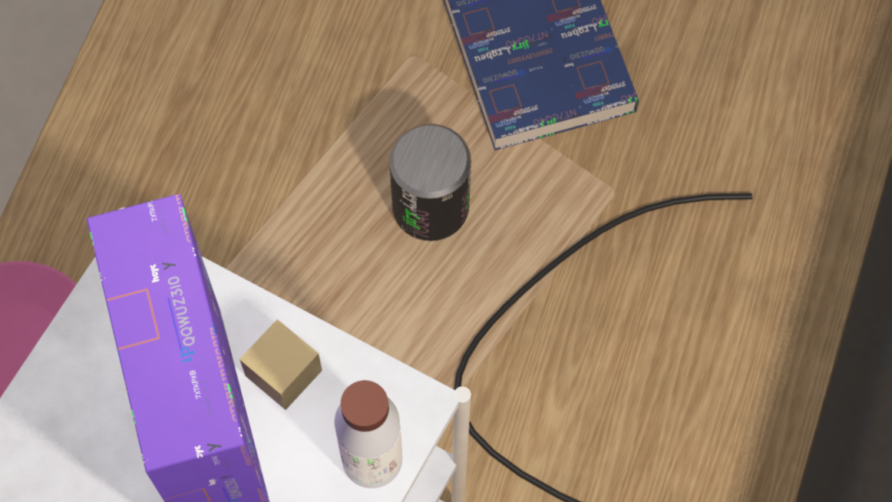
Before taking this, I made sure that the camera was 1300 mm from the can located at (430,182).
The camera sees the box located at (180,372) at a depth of 843 mm.
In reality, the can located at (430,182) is 60 mm wide.
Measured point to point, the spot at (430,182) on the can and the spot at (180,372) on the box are 490 mm apart.
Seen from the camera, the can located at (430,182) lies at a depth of 1300 mm.
